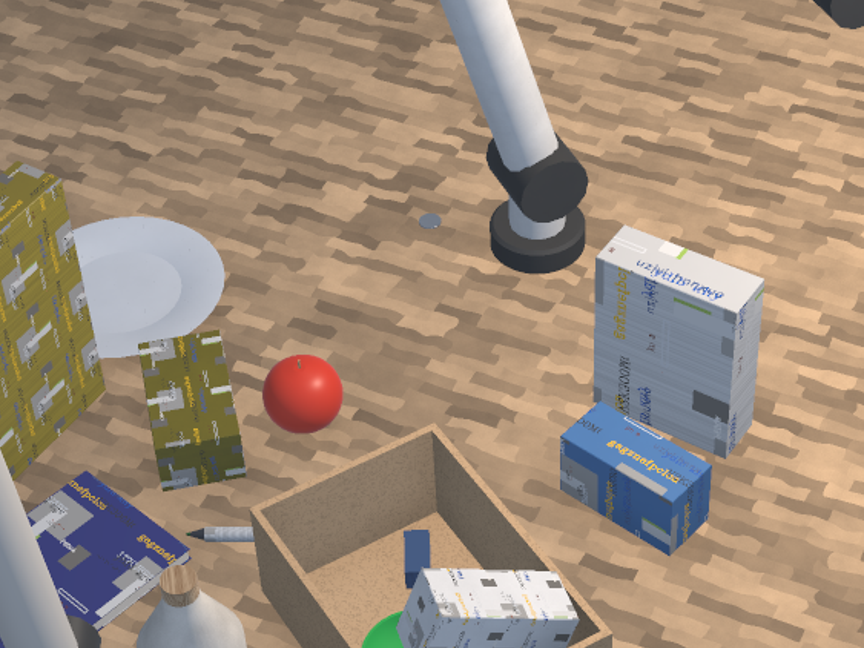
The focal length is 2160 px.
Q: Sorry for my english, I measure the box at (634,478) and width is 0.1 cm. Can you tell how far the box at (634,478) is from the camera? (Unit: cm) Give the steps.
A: 0.1 cm can't be right, so I'll go by the picture.
Real size ~ 9.7 cm
Endpoints: (609, 518), (659, 435)
Size in pixels = sqrt((659 - 609)**2 + (518 - 435)**2) = 97 px
Distance from the camera = focal length * real size / size in pixels = 2160 * 9.7 / 97 = 216.0 cm
